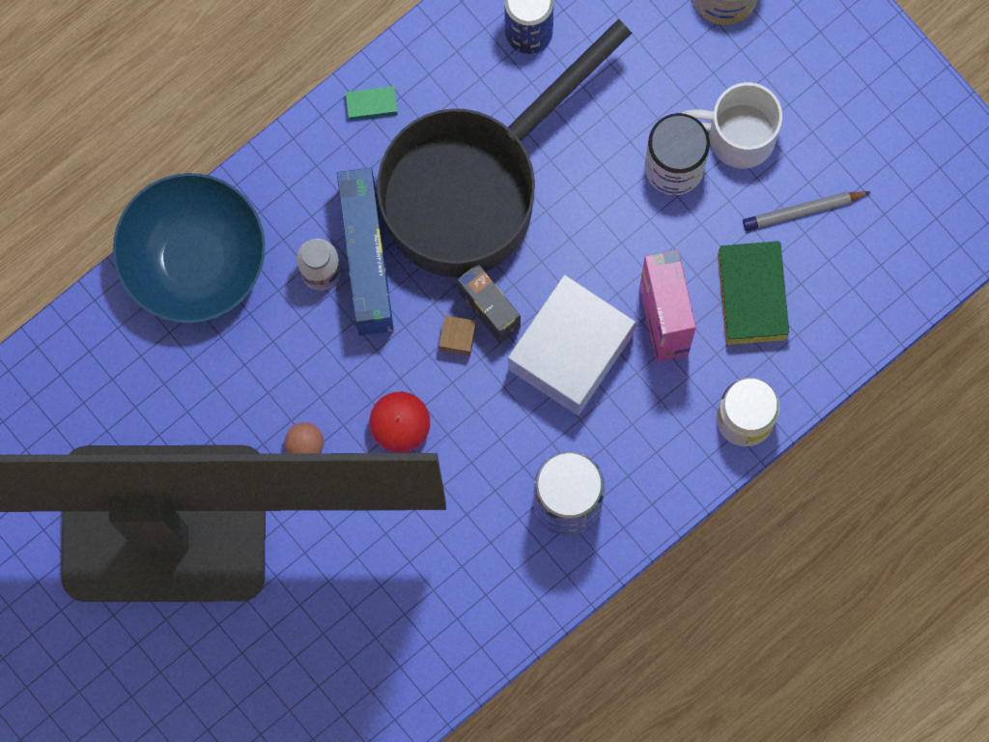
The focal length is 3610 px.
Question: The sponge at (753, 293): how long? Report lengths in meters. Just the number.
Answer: 0.11

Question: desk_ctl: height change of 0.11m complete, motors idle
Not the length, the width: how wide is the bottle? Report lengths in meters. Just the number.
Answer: 0.04

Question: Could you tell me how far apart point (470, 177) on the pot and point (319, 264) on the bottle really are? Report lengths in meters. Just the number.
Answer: 0.22

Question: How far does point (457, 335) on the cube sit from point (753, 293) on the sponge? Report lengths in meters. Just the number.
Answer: 0.32

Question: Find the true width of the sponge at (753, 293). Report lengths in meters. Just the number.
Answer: 0.07

